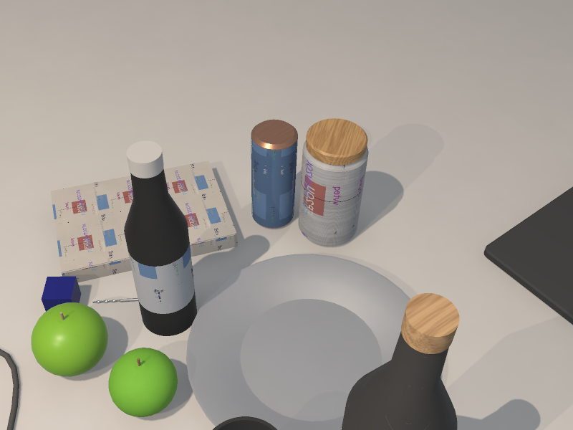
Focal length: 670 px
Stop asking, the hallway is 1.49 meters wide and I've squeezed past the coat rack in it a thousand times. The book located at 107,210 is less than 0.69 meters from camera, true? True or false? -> False
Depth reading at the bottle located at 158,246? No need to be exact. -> About 0.62 meters
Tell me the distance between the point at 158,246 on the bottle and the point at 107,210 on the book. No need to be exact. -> About 0.22 meters
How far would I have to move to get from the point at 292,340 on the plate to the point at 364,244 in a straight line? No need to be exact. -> About 0.17 meters
